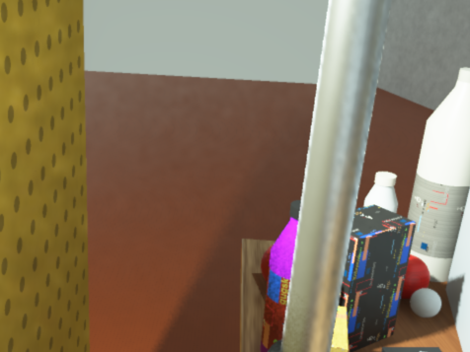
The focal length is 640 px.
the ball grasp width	4 cm
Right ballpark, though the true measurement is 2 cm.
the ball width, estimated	2 cm
